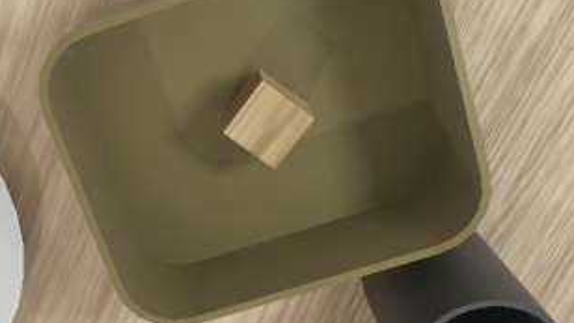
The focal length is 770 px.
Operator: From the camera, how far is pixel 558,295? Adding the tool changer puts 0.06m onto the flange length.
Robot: 0.458m
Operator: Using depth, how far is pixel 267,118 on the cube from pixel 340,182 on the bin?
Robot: 0.068m
